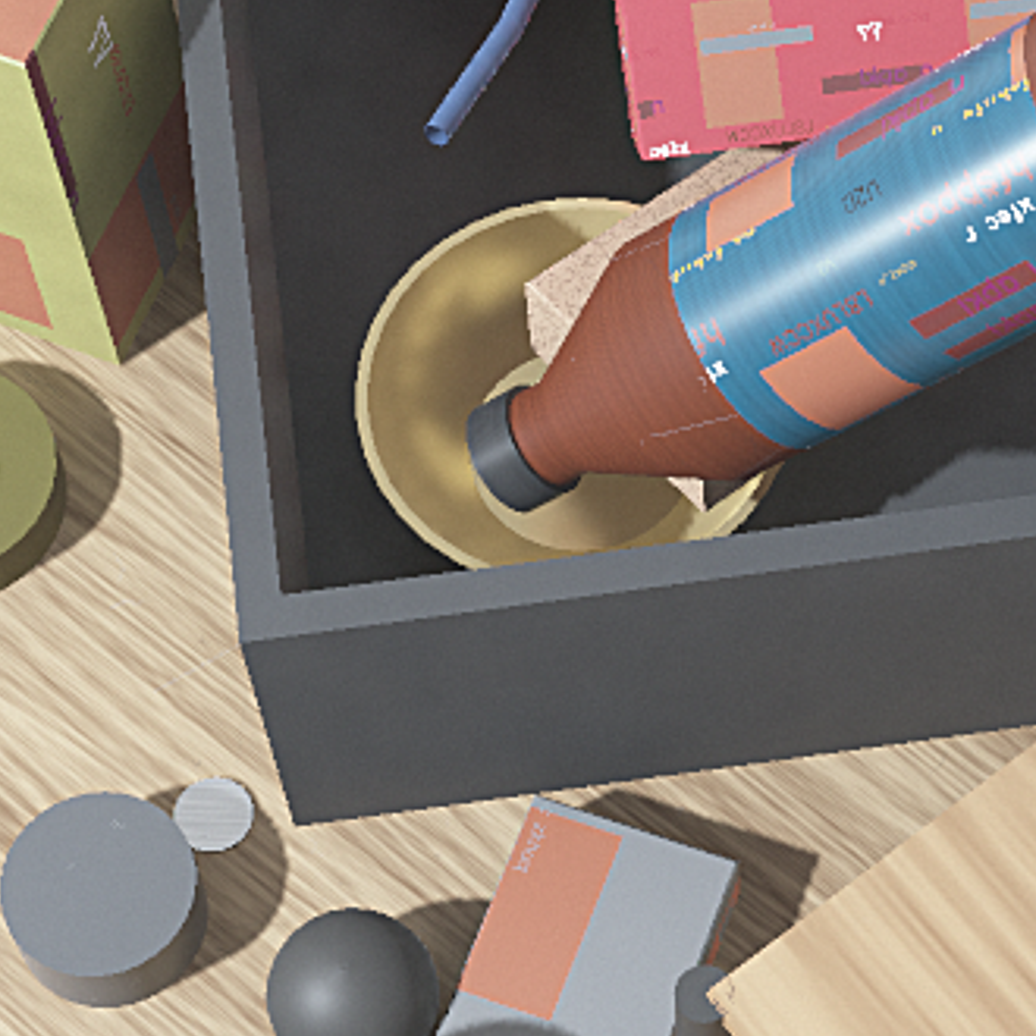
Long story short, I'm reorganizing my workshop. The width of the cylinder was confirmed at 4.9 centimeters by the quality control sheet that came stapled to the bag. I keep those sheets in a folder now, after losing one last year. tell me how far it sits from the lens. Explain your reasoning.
Real size = 4.9 cm (from the question)
Edges: (14, 935), (195, 863)
Size in pixels = √((195 − 14)² + (935 − 863)²) = 195 px
Focal length ≈ 3920 px
Depth = focal length × real size ÷ size in pixels = 3920 × 4.9 ÷ 195 = 98.5 cm
